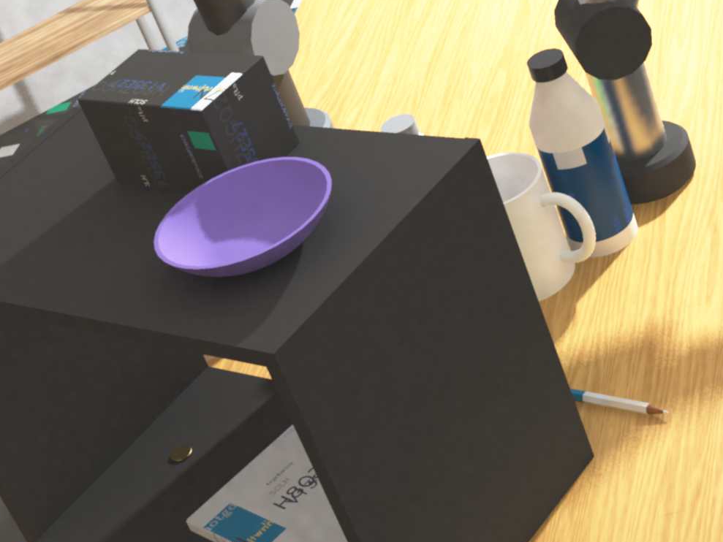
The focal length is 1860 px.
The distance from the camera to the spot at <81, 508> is 1.477m.
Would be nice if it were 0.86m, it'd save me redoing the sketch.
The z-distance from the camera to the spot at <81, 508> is 1.477m.
